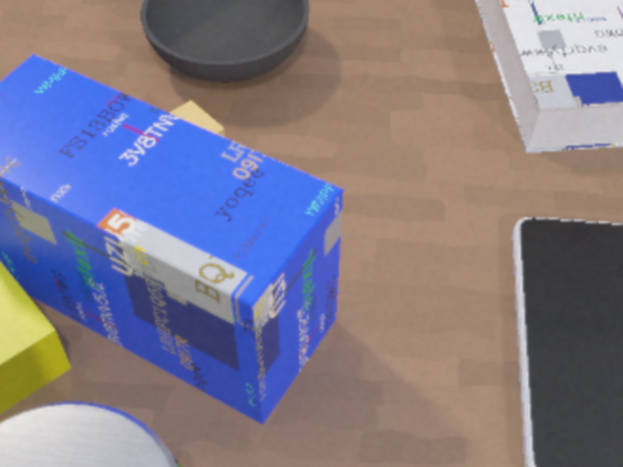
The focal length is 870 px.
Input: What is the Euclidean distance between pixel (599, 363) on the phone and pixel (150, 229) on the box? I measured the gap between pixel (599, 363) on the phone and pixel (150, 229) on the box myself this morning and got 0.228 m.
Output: 0.228 m
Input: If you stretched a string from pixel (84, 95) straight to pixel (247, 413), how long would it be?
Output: 0.169 m
